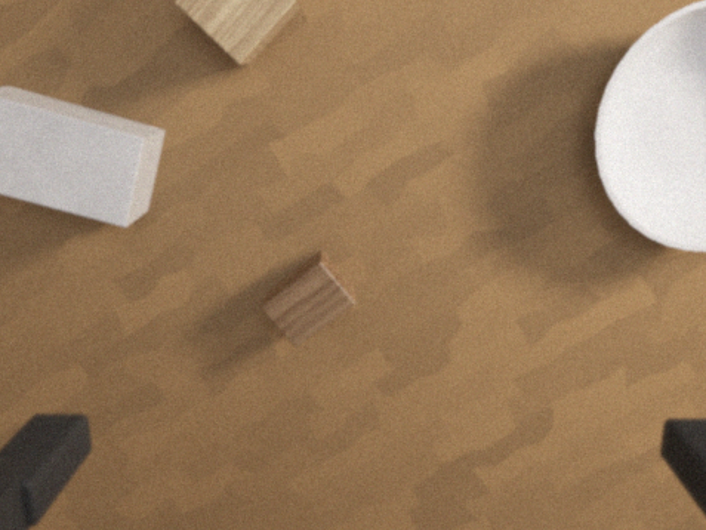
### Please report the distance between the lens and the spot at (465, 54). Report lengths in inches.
15.4 in

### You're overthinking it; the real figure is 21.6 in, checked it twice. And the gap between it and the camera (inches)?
21.6 in

